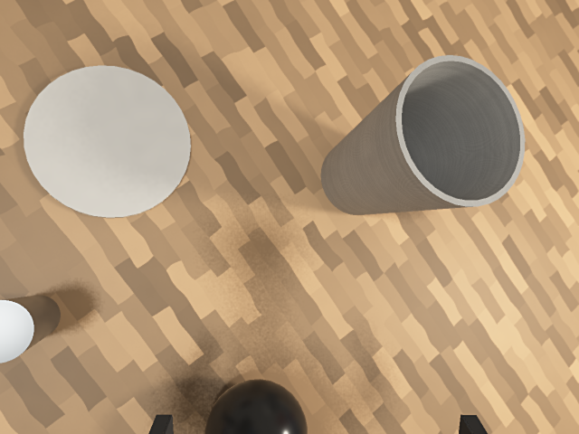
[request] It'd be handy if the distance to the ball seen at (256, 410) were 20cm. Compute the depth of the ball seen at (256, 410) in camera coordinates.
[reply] about 24.2cm
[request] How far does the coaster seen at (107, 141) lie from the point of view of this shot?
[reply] about 27.9cm
